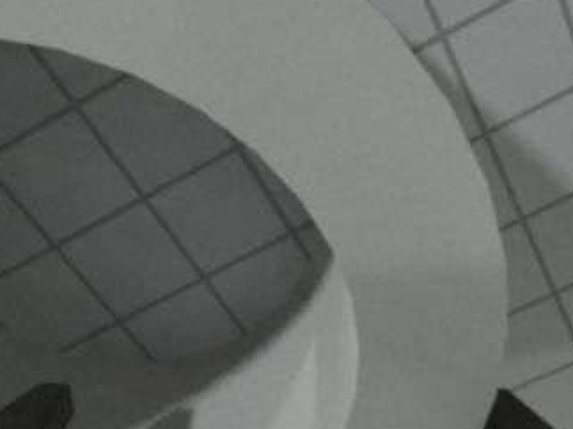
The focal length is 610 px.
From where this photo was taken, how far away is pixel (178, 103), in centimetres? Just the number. 10.5
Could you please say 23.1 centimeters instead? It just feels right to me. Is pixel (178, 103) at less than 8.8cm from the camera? no
